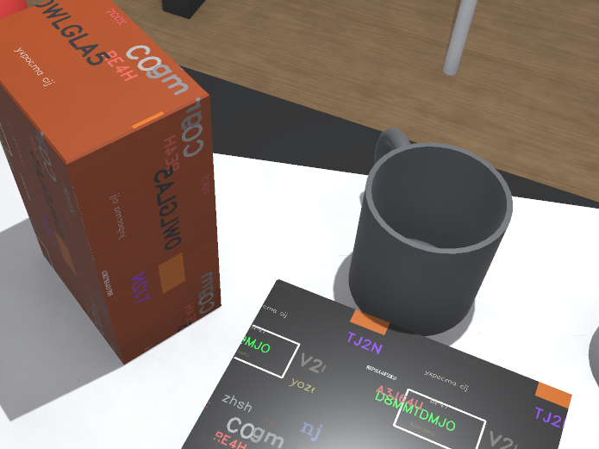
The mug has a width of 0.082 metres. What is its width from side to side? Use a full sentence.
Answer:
Width-wise, the mug comes in at 0.082 metres.
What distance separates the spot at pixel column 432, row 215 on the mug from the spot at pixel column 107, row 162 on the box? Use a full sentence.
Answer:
In the real scene, the spot at pixel column 432, row 215 on the mug and the spot at pixel column 107, row 162 on the box are separated by 0.258 metres, point to point.
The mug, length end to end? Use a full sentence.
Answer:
The span of the mug along its longest direction is 0.118 metres.
